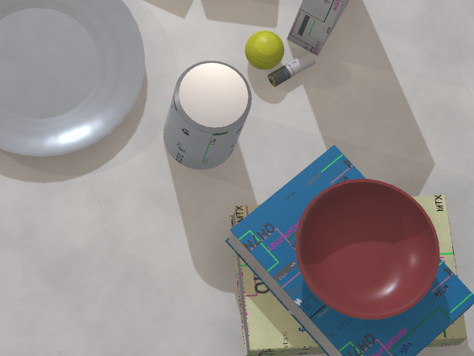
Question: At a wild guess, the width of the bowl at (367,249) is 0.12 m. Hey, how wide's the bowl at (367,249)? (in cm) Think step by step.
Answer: Distance from the camera: about 168.6 cm
Endpoints: (295, 249), (438, 249)
Size in pixels = 438 - 295 = 143 px
Focal length: about 1810 px
True size = distance from the camera * size in pixels / focal length = 168.6 * 143 / 1810 = 13.3 cm
